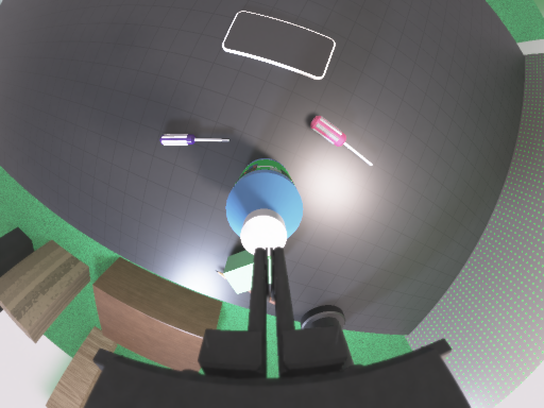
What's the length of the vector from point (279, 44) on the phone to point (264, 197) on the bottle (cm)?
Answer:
21.1 cm.
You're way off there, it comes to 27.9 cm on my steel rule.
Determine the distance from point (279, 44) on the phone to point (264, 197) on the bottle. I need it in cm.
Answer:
27.9 cm.
